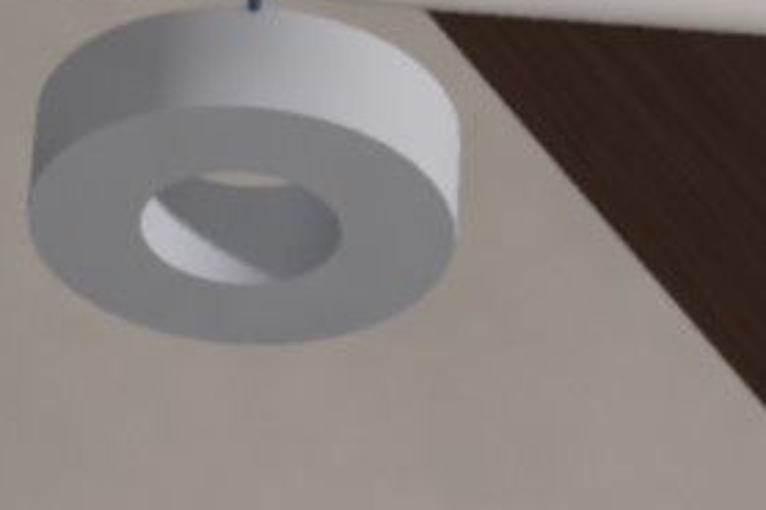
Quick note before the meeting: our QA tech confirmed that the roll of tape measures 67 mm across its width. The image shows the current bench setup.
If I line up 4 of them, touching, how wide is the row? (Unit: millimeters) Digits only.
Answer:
268
